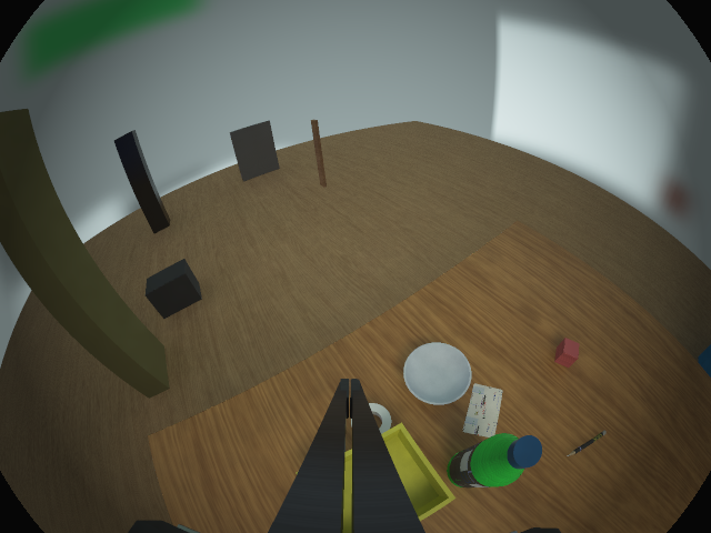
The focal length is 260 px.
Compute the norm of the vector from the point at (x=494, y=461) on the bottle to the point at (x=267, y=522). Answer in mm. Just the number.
311

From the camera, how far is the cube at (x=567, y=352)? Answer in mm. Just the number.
326

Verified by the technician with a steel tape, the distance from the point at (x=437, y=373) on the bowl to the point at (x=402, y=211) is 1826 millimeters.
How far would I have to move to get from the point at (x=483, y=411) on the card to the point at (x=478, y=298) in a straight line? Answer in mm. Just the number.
242

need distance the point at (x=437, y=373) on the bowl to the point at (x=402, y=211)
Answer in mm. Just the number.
1826

